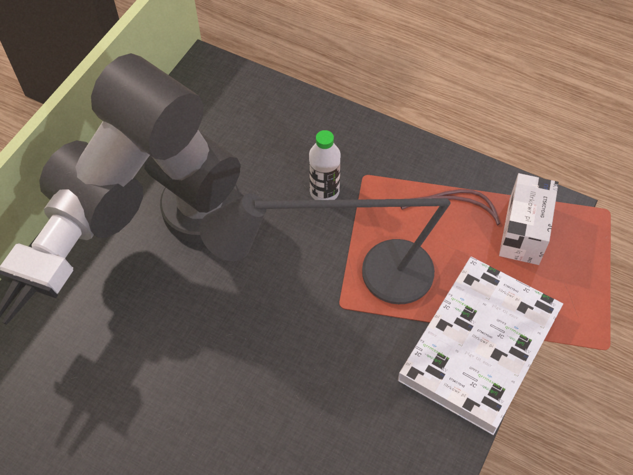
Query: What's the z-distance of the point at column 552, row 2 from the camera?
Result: 9.4 ft
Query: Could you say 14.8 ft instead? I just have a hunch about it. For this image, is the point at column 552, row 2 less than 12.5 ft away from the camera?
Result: yes
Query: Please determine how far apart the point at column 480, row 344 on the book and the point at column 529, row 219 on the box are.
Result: 0.8 ft
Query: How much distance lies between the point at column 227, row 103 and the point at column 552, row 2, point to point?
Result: 5.3 ft
